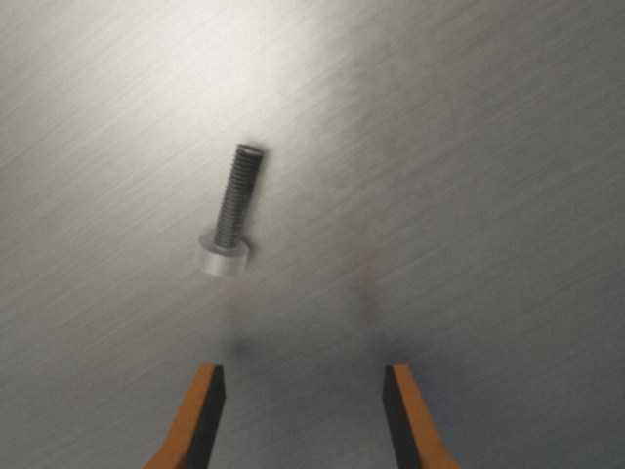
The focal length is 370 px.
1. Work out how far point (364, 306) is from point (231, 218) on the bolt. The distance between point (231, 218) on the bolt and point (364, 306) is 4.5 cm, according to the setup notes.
4.5 cm.
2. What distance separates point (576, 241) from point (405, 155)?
5.3 cm.
